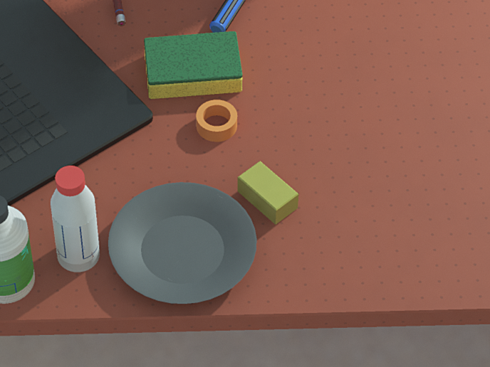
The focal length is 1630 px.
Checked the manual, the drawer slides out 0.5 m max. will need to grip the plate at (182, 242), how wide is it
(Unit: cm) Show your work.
Distance from the camera ≈ 176.8 cm
Edge pixels: (108, 242), (256, 242)
Span in the image = 256 - 108 = 148 px
Real span = distance from the camera * span in the image / focal length = 176.8 * 148 / 1630 = 16.1 cm
